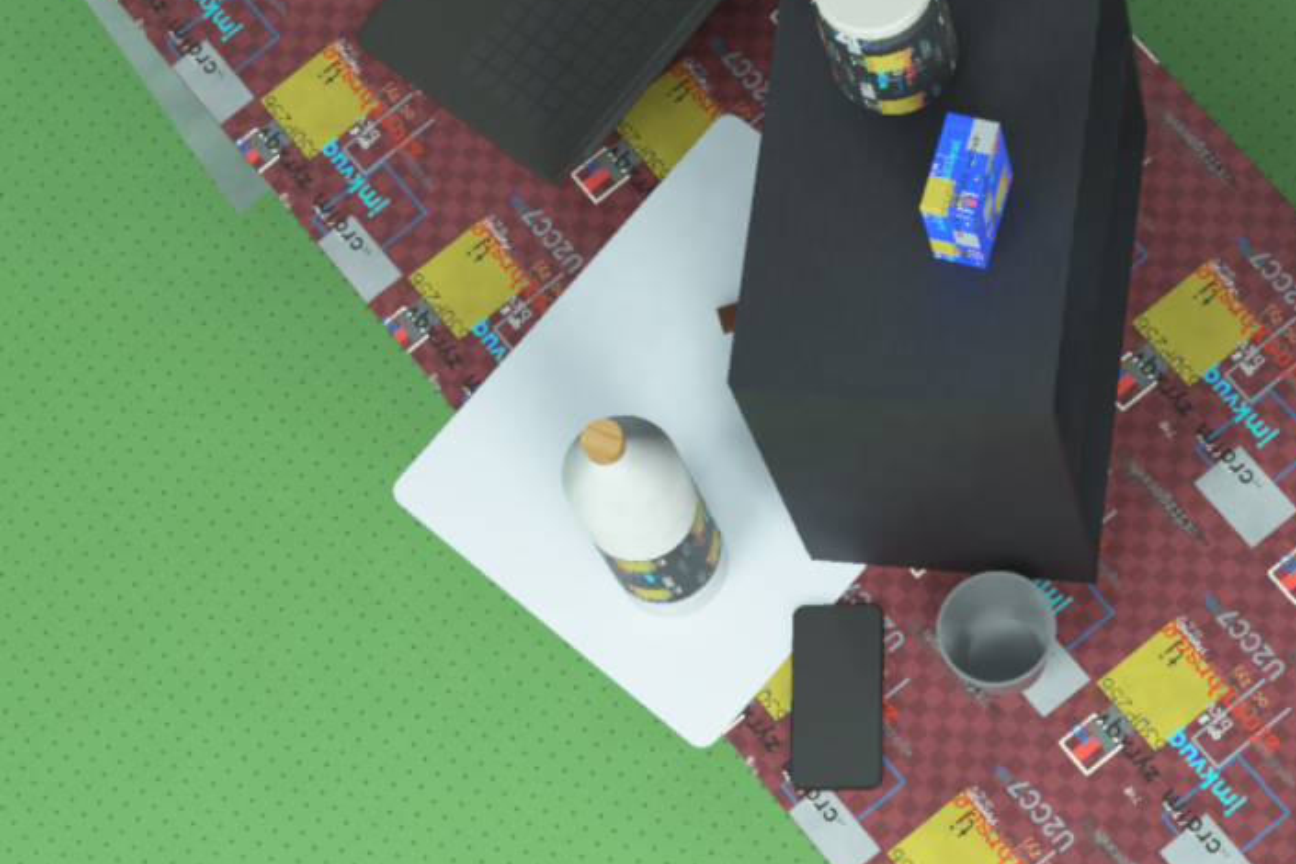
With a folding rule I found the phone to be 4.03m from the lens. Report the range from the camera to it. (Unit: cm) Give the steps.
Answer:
Depth ≈ 403.0 cm (your figure)
No estimate is needed, so the answer is 403.0 cm.
